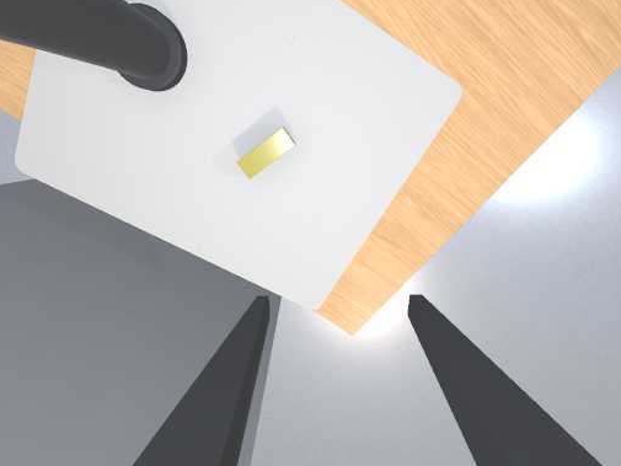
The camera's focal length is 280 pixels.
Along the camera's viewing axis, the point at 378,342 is 49.5 inches out.
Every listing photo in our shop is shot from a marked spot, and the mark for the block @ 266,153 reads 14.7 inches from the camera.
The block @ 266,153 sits 14.7 inches from the camera.
